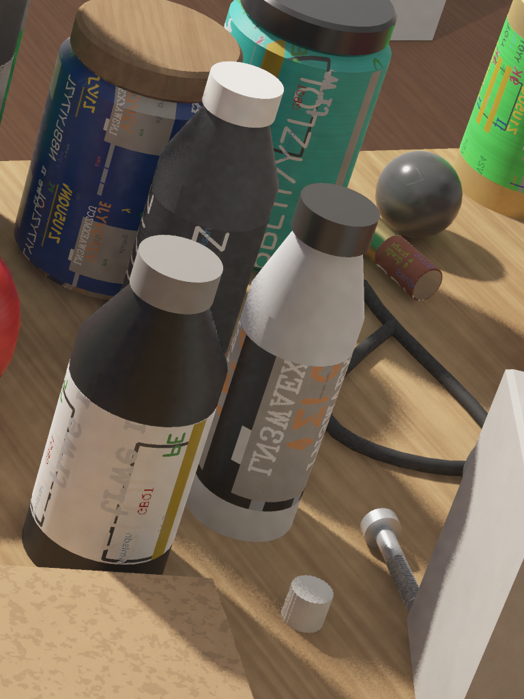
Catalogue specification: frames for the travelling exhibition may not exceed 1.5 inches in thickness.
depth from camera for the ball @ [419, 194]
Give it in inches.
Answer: 43.7 inches
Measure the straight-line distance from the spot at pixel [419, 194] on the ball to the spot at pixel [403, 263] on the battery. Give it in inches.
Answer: 1.8 inches
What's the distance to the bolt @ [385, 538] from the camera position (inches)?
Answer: 35.3 inches
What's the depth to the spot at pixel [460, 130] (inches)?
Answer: 139 inches
